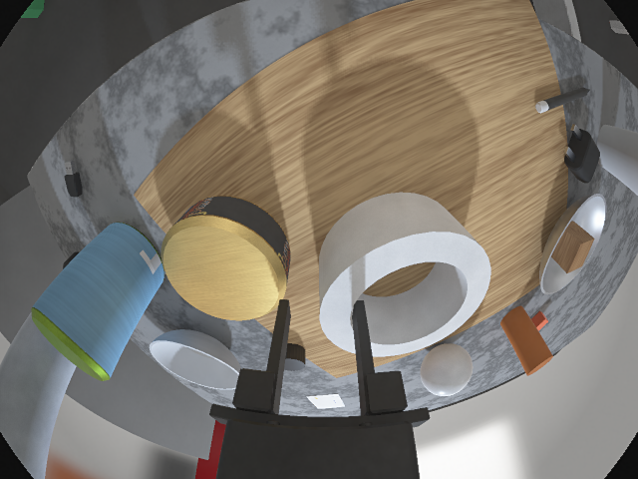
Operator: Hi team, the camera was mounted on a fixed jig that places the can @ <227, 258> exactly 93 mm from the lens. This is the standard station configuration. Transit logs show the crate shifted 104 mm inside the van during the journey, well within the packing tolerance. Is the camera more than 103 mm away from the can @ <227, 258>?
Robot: no
